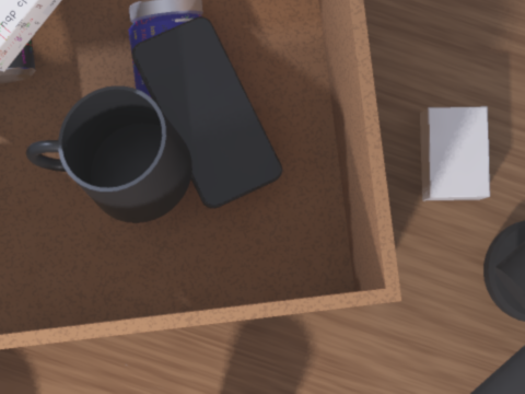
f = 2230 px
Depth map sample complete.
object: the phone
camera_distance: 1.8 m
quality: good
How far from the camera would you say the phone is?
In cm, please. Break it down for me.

Depth = 180.0 cm (from the question)
No estimate is needed, so the answer is 180.0 cm.
